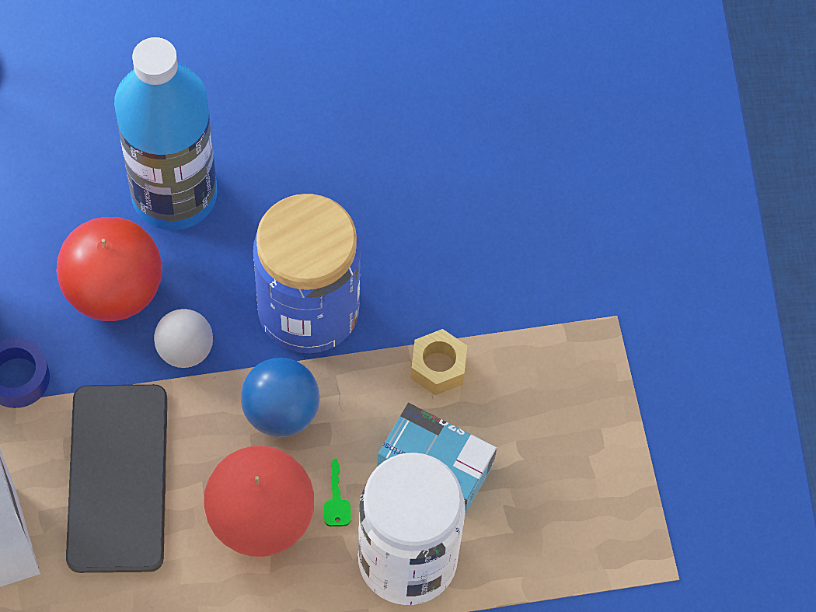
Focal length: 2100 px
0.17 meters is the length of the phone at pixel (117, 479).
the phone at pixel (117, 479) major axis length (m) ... 0.17
